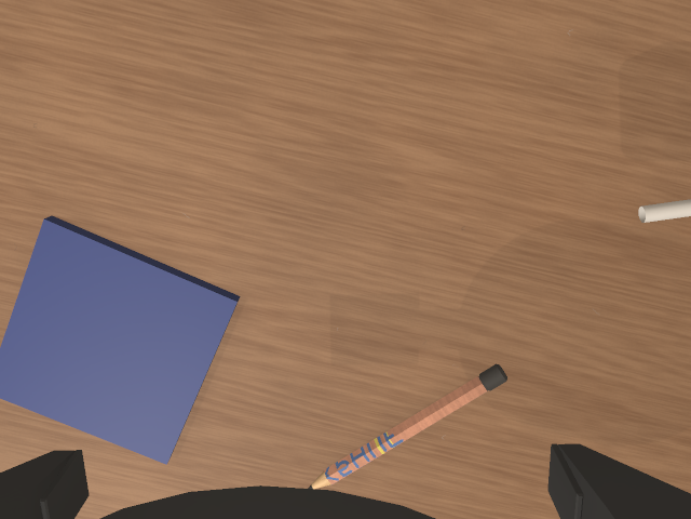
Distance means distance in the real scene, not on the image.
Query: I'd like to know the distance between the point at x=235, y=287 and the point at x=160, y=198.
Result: I'd say 1.7 in.
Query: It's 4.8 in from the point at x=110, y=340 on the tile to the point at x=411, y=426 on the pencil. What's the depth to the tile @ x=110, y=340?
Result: The depth is 9.9 in.
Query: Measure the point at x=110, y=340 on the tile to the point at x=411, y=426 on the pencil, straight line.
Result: Straight line: 4.8 in.
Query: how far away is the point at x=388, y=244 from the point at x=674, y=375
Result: 5 in
